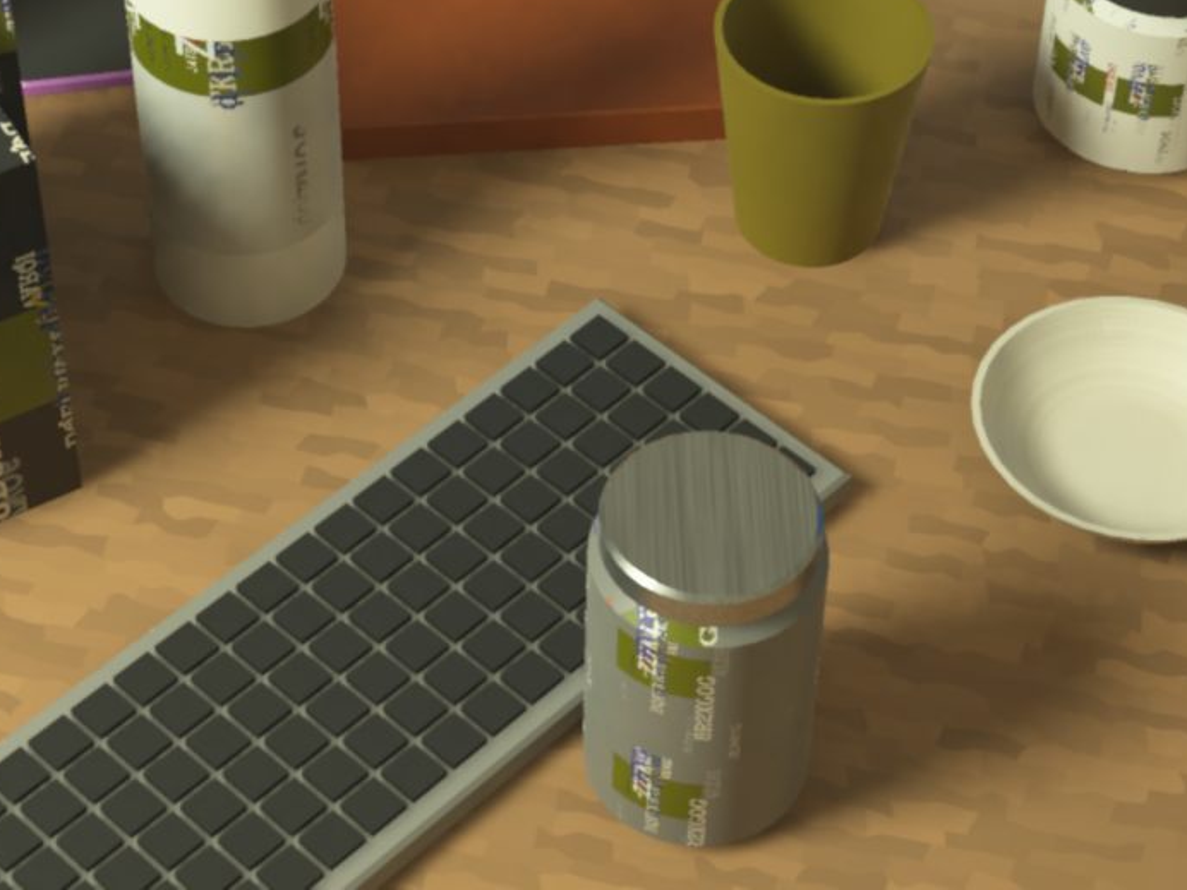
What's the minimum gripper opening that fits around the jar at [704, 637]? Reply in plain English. Close to 2.9 in.
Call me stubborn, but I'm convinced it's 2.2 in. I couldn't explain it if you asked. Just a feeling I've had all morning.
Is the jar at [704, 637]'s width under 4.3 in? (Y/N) Y
